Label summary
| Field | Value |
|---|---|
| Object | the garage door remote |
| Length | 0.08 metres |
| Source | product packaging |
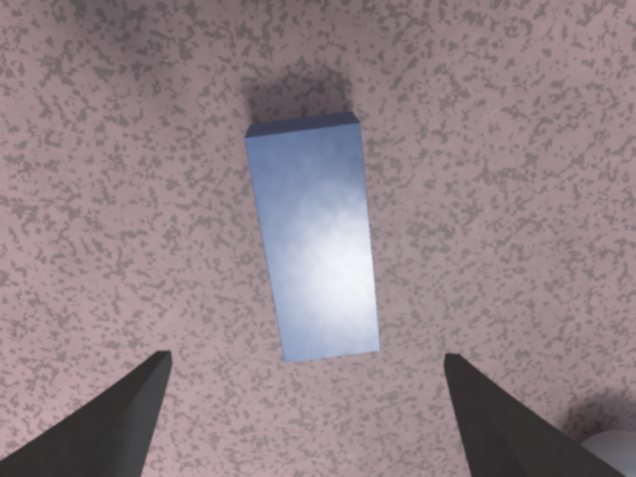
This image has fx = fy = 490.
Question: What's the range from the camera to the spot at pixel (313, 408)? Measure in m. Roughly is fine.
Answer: 0.25 metres

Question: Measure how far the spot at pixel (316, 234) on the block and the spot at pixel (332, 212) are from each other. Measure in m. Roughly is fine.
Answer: 0.01 metres

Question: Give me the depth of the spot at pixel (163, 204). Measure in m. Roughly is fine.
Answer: 0.2 metres

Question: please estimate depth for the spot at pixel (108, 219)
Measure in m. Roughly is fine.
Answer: 0.2 metres

